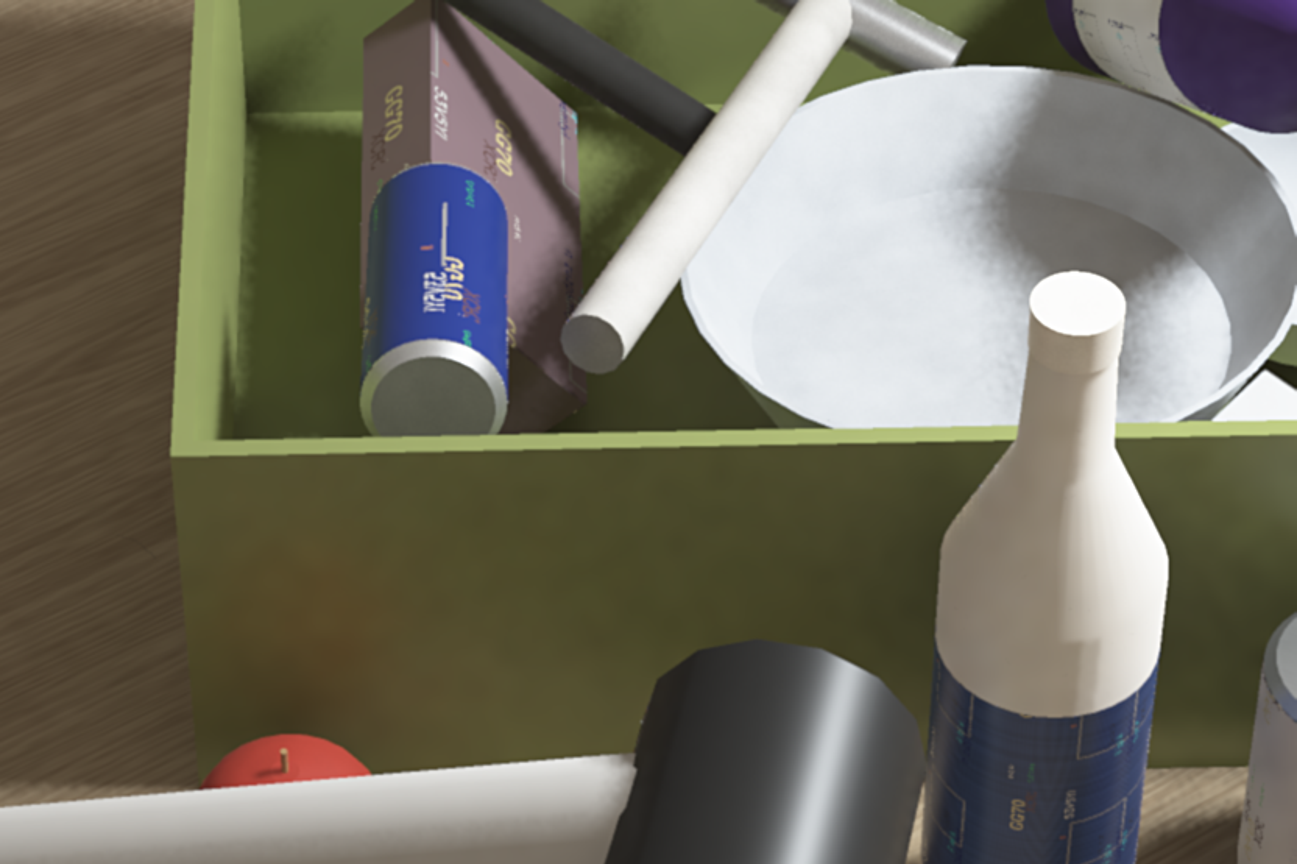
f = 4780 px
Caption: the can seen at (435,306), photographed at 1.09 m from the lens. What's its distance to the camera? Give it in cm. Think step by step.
Depth ≈ 109.0 cm (given)
Answer: 109.0 cm
